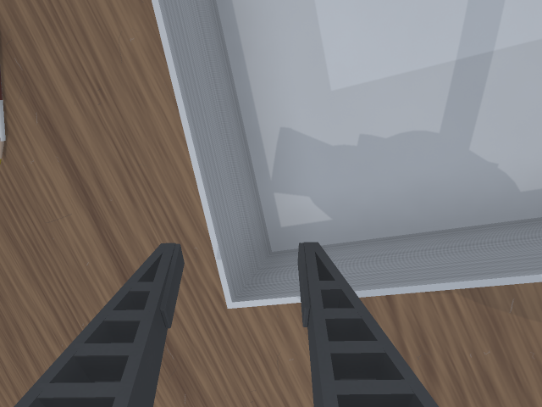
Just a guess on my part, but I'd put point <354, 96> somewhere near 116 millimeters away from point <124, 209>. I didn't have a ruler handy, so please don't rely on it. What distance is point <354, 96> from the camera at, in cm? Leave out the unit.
22.9
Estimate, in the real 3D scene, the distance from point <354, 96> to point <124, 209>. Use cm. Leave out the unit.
18.6
